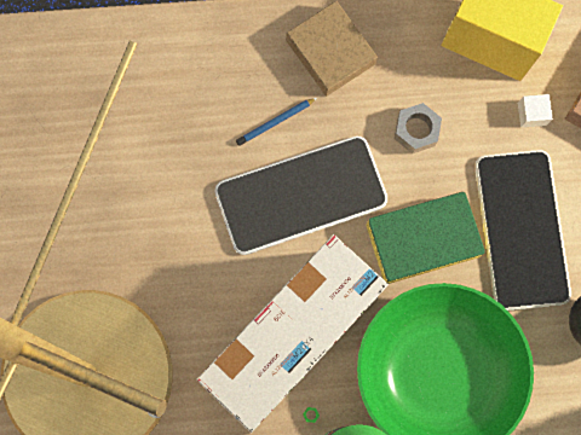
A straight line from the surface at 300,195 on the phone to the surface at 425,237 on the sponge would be 11.9 cm long.
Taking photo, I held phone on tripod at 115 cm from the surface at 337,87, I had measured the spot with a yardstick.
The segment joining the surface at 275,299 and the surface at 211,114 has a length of 21.3 cm.
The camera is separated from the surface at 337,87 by 115 cm.
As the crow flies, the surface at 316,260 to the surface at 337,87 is 19.5 cm.
